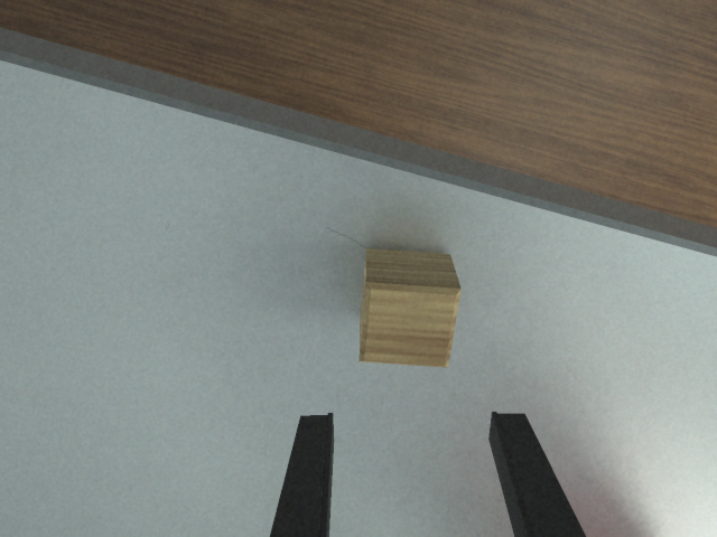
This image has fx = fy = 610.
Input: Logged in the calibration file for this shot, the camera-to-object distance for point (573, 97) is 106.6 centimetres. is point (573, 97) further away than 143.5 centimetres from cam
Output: No.
